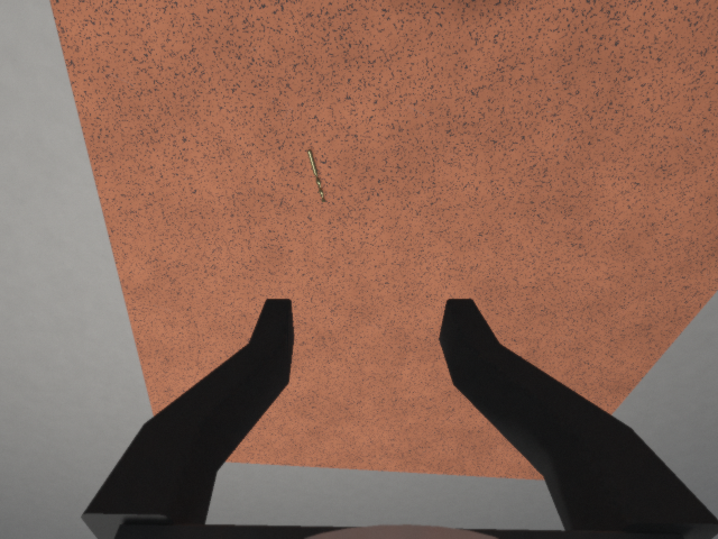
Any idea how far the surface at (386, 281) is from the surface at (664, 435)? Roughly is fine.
2.49 meters
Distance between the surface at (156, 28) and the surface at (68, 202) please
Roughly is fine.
1.21 meters
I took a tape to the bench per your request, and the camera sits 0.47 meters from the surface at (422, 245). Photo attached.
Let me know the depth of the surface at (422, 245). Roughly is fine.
0.47 meters
